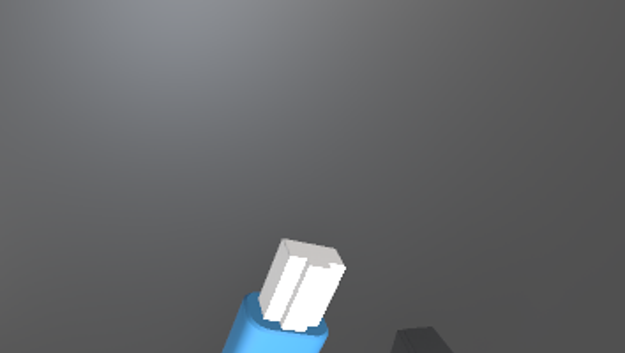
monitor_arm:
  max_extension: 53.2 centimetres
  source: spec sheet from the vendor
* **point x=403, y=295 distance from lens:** 11.9 centimetres
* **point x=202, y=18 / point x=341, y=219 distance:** 4.8 centimetres
